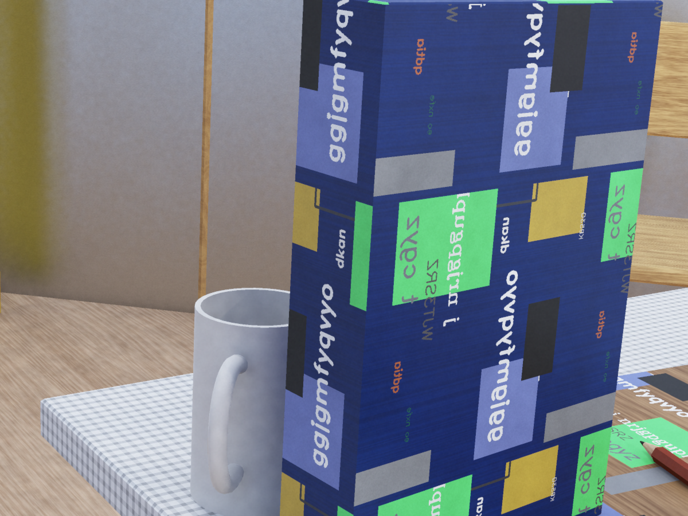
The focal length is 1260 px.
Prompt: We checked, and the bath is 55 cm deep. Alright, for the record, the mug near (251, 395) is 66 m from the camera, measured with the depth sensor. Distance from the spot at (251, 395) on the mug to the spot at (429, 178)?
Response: 17.4 cm

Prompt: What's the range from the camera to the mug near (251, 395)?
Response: Roughly 65.7 cm. The 66 m figure must have the wrong number or unit.

